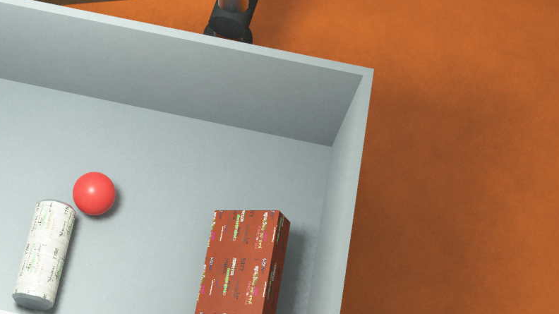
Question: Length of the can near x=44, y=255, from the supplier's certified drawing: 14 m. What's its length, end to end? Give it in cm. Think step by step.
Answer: 14 m can't be right, so I'll go by the picture.
Depth ≈ 155.5 cm
Edges: (30, 307), (57, 200)
Apparent span = sqrt((57 - 30)^2 + (307 - 200)^2) = 110 px
Focal length ≈ 1230 px
True span = depth * apparent span / focal length = 155.5 * 110 / 1230 = 13.9 cm
